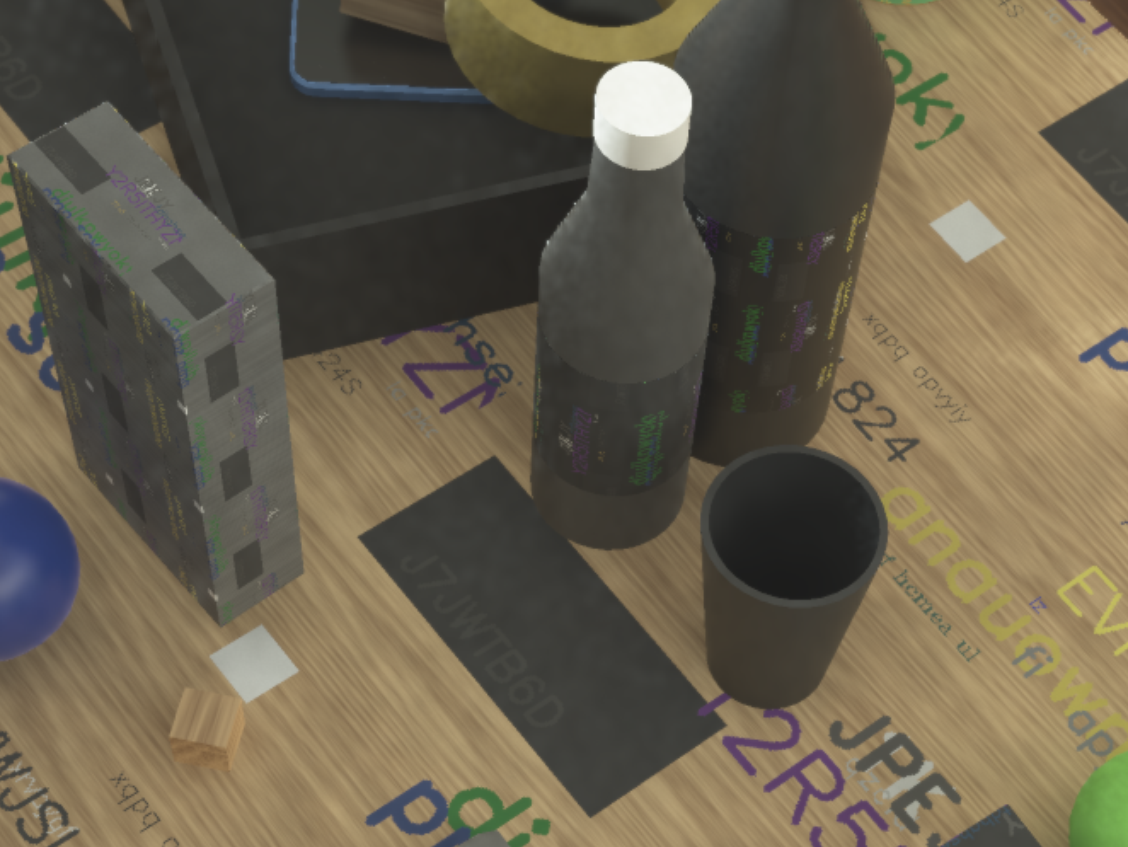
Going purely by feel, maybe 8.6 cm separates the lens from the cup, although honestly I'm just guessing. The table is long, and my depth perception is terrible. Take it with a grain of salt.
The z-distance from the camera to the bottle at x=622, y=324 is 90 cm.
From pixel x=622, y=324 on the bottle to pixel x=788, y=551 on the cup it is 12.8 cm.
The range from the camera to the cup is 99.2 cm.
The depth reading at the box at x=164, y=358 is 84.1 cm.
